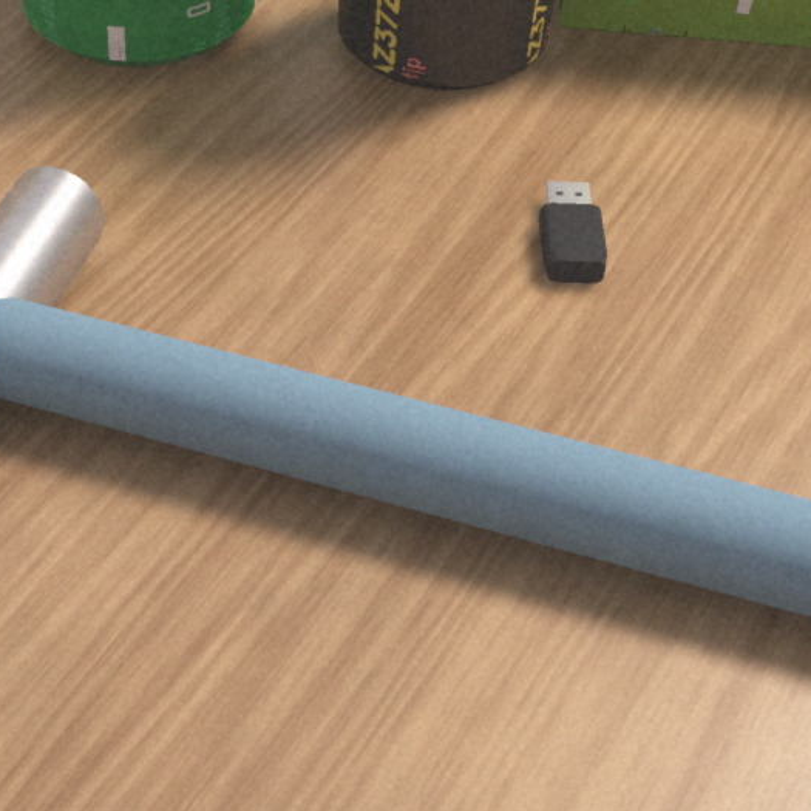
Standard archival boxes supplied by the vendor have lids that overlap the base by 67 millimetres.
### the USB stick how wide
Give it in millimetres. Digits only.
17

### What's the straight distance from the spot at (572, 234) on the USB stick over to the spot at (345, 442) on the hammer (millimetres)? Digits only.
113

